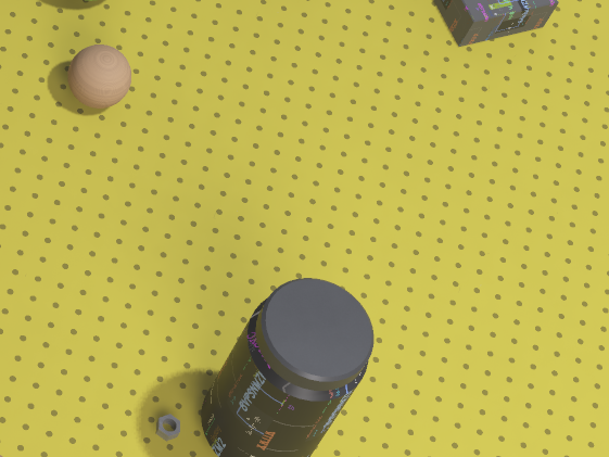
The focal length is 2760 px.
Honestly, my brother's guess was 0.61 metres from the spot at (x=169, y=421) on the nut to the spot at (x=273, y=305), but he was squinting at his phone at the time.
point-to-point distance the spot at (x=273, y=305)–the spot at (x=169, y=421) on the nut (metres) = 0.13
